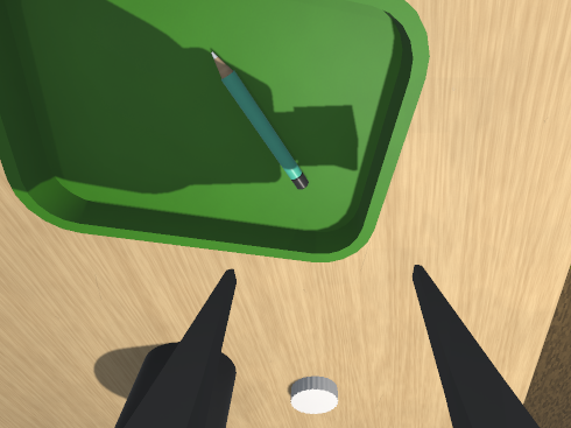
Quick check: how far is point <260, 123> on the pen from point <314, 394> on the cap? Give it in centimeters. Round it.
28
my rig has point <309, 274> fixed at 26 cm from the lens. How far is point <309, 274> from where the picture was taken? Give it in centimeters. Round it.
26
